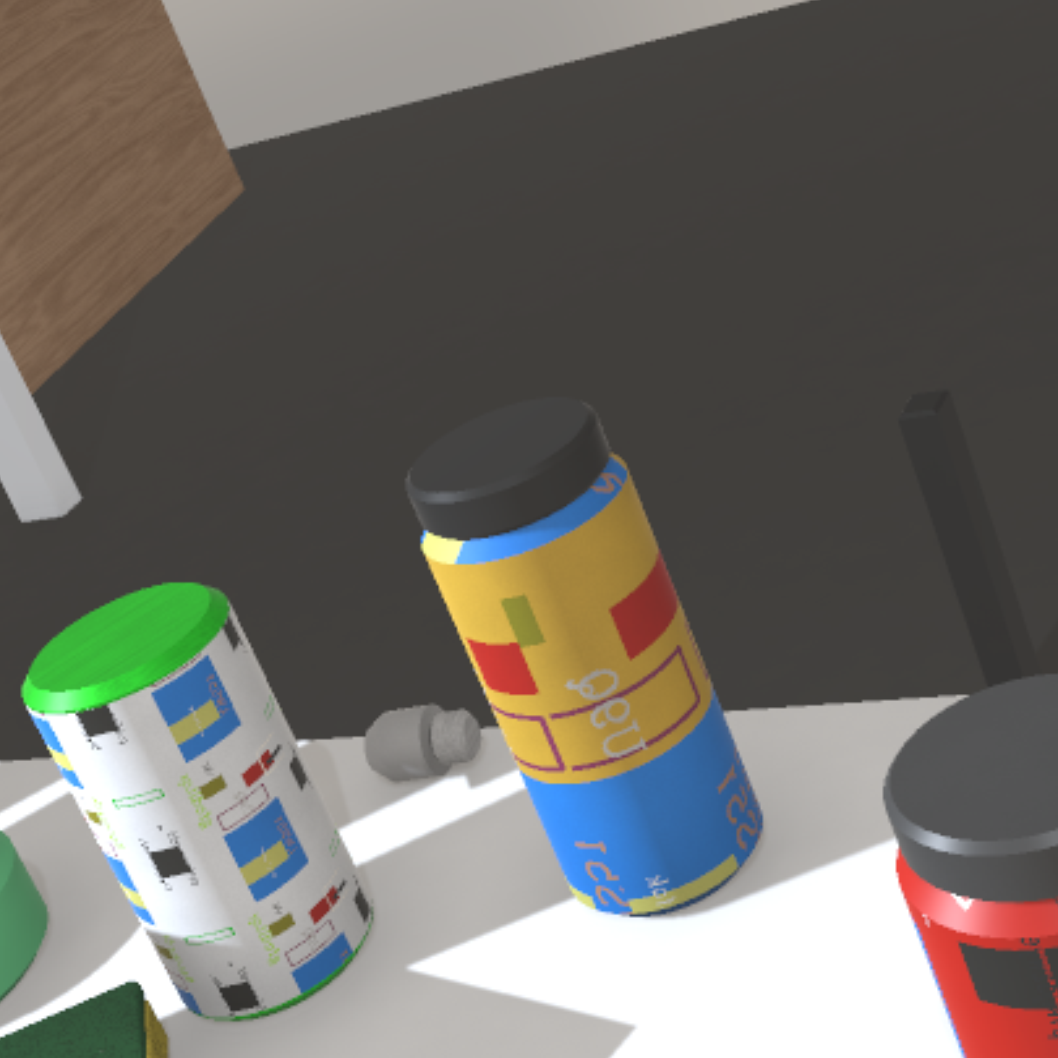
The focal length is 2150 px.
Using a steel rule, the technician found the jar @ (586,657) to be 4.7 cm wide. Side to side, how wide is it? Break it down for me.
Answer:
True size = 4.7 cm, as given
So the width is 4.7 cm.
